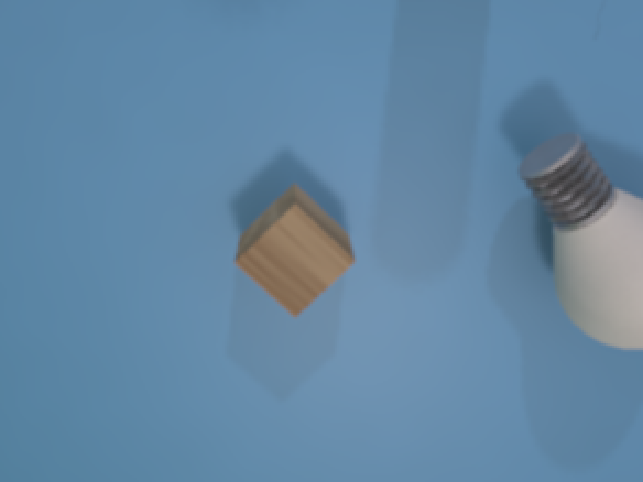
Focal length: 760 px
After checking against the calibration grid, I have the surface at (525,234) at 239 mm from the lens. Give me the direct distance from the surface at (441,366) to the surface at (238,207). 85 mm
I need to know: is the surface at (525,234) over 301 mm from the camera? no
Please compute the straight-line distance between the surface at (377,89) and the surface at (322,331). 79 mm
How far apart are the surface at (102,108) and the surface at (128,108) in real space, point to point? 8 mm
